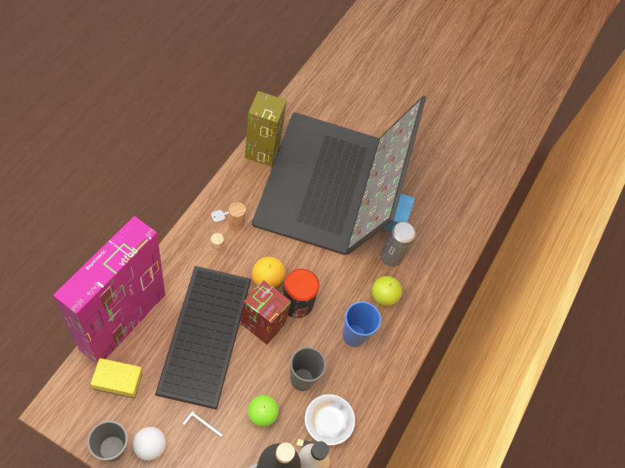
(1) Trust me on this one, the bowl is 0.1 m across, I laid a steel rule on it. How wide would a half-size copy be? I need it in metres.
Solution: 0.05 m.
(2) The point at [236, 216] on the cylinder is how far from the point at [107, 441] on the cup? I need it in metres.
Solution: 0.54 m.
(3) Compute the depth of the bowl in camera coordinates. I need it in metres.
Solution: 1.51 m.
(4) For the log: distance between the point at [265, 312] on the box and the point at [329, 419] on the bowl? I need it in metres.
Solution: 0.26 m.
